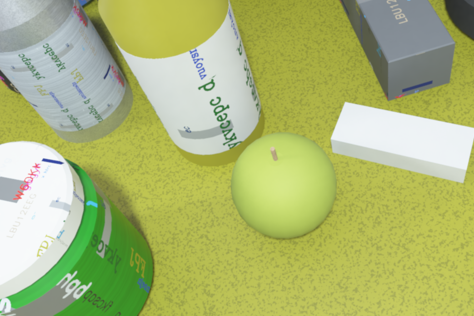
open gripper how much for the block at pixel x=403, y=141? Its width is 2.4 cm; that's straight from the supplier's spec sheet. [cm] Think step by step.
True size = 2.4 cm (given)
There's nothing to calculate: the width is 2.4 cm.
